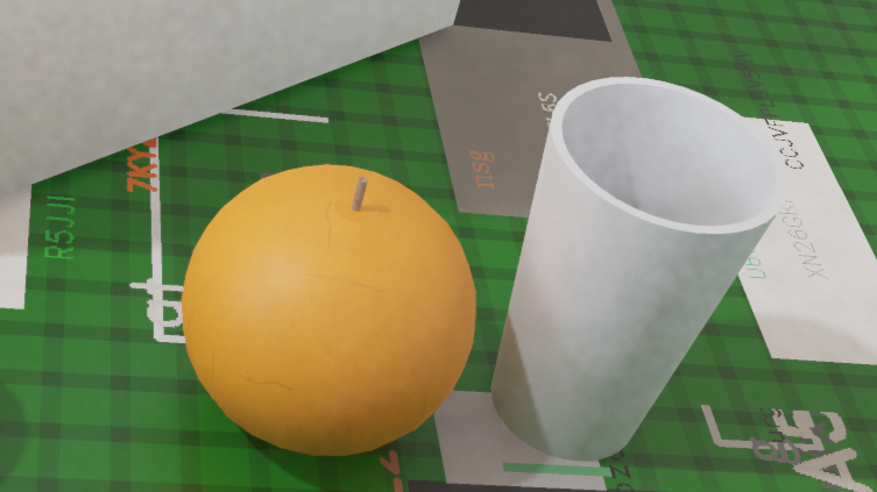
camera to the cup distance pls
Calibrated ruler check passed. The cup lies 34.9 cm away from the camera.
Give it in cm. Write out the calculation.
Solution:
Distance ≈ 34.9 cm (from the question)
No estimate is needed, so the answer is 34.9 cm.
